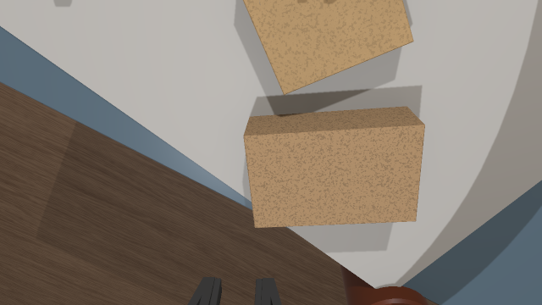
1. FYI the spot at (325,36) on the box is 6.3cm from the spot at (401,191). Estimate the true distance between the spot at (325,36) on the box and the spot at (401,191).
It comes to 6.3cm.
